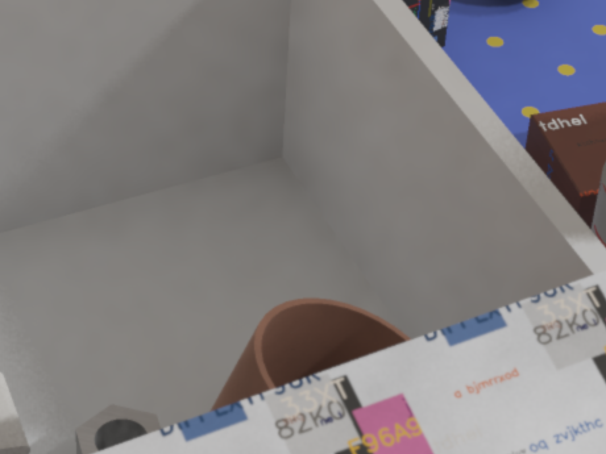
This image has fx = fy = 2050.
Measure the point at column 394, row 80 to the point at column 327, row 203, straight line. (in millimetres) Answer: About 138 millimeters.
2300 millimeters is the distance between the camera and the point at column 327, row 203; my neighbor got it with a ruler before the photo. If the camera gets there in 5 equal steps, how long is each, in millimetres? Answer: 460 millimeters.
